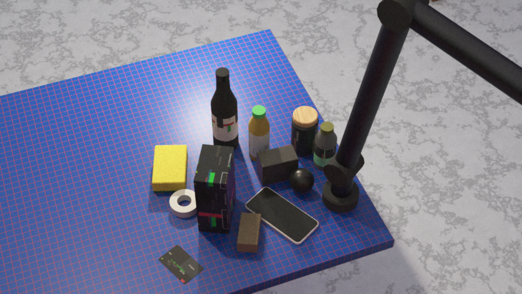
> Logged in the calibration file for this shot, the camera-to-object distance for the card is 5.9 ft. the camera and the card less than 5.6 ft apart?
no
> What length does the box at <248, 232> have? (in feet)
0.3 ft.
